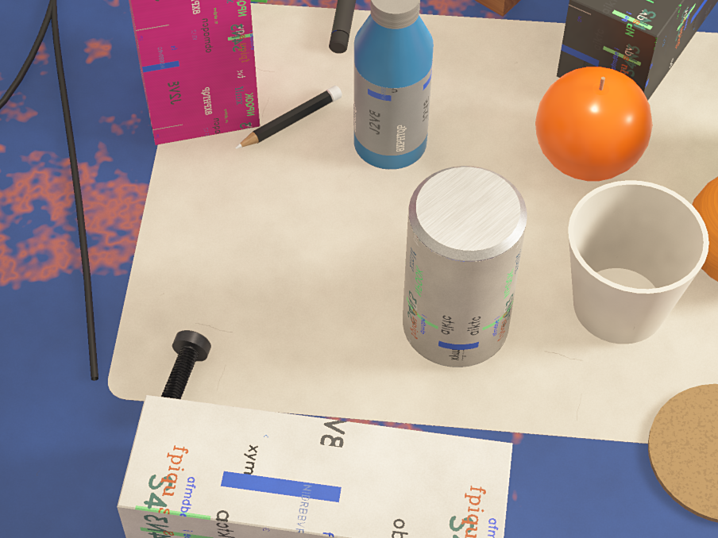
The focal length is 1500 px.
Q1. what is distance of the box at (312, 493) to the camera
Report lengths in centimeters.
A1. 80.1

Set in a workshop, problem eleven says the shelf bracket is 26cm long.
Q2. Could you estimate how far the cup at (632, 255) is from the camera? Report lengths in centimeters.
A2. 94.2

